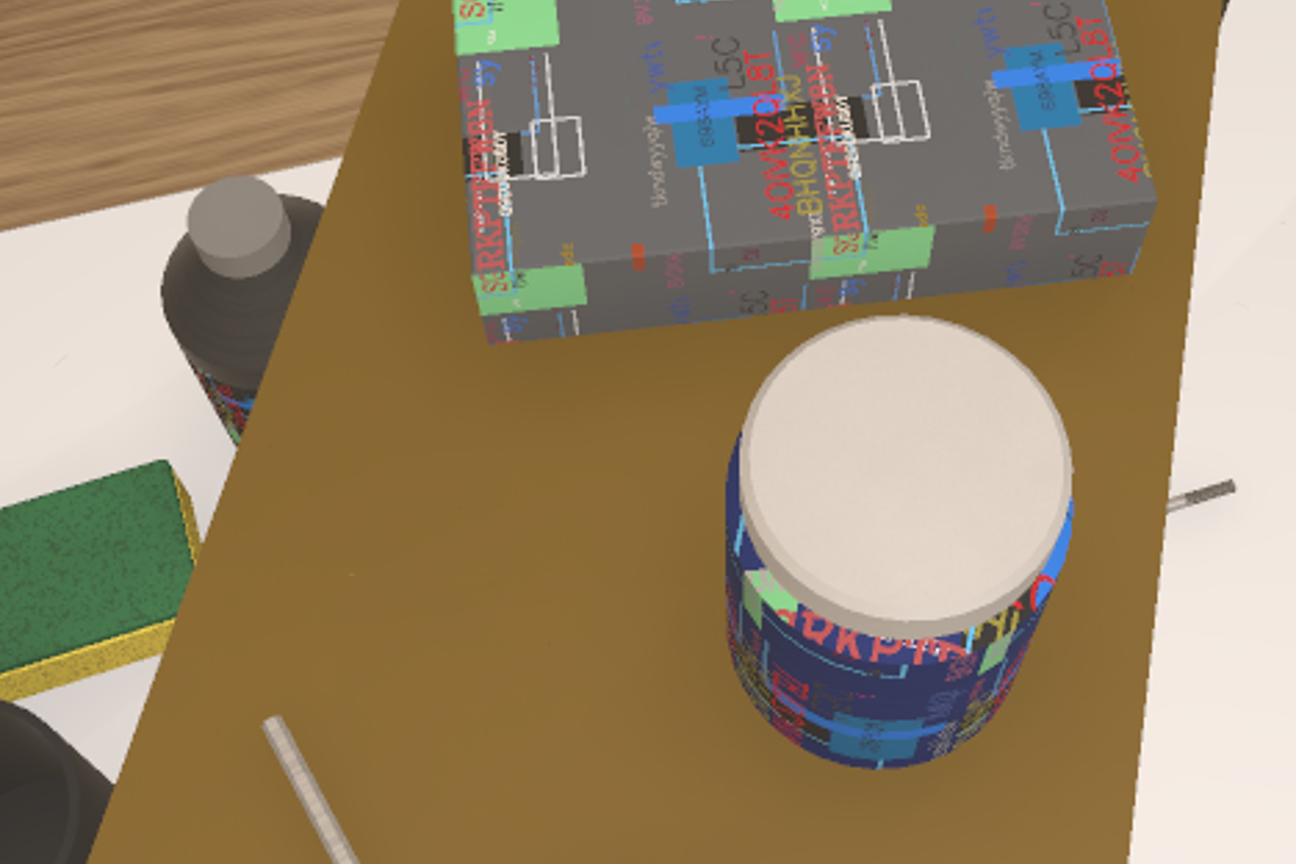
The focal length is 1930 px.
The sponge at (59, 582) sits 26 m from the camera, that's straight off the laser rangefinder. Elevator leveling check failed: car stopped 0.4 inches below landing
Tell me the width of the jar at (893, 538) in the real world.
2.7 inches
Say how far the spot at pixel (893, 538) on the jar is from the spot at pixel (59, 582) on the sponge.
15.3 inches
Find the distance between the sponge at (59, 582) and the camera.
About 25.8 inches, going by the photo. Is 26 m a typo?
